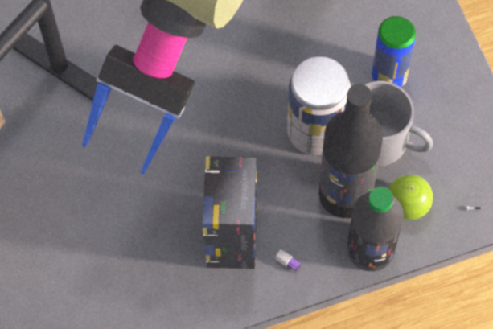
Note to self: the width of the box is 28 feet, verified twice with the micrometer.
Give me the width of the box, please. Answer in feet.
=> That 28 feet doesn't fit this picture. I'd estimate 0.2 feet.
